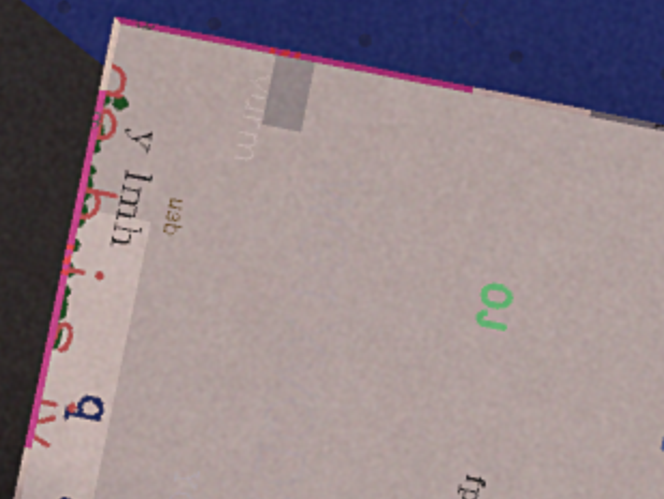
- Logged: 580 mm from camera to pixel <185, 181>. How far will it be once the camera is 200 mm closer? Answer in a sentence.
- That comes to 380 mm.
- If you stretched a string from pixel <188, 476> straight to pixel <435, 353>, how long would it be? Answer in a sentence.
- The distance from pixel <188, 476> to pixel <435, 353> is 29 mm.
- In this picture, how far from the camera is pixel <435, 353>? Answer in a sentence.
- Along the camera's viewing axis, pixel <435, 353> is 577 mm out.
